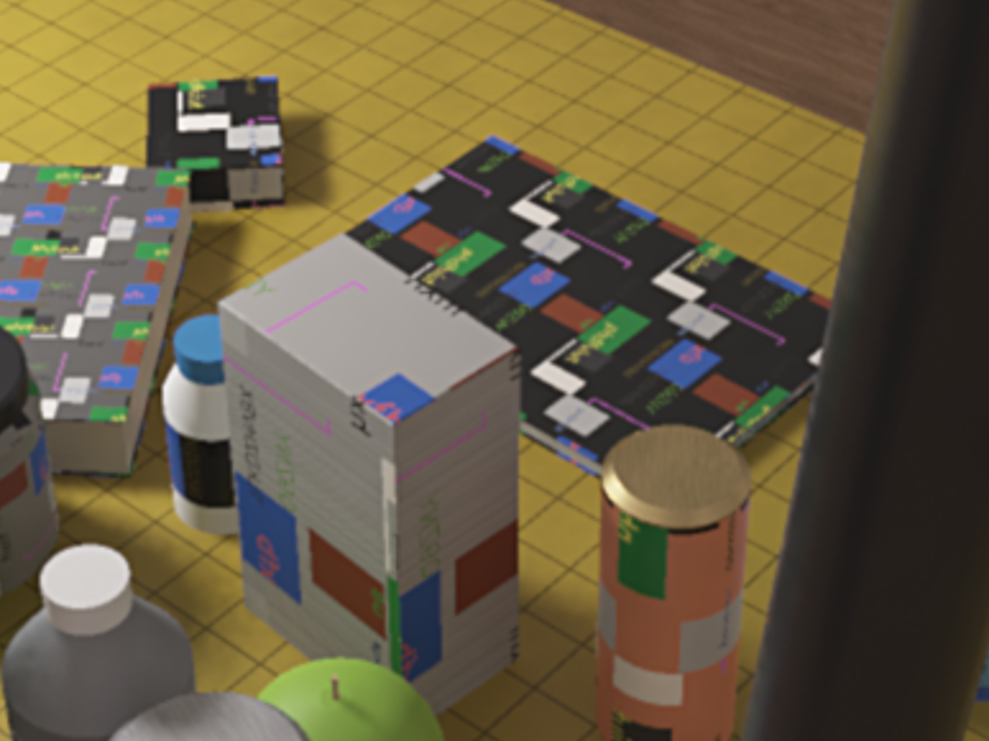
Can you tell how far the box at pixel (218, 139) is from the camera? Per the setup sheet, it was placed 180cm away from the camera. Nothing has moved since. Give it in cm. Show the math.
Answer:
Distance from the camera = 180.0 cm (given)
There's nothing to calculate: the depth is 180.0 cm.
